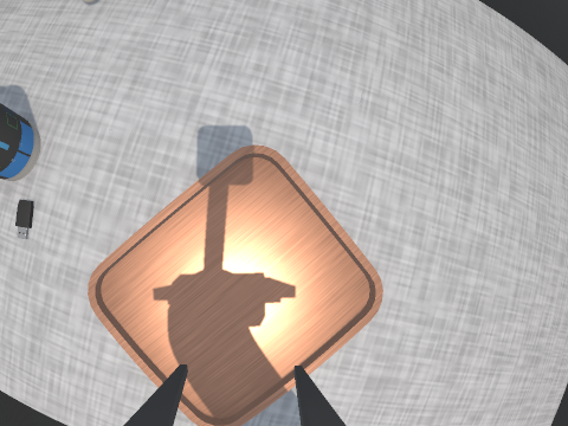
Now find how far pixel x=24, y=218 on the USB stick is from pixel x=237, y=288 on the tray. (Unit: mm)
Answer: 230 mm
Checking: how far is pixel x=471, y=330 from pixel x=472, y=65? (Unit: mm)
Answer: 335 mm
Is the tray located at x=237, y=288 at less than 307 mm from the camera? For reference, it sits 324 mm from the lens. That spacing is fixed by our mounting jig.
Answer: no
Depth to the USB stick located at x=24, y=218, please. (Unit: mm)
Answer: 289 mm
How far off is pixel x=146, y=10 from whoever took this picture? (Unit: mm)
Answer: 337 mm
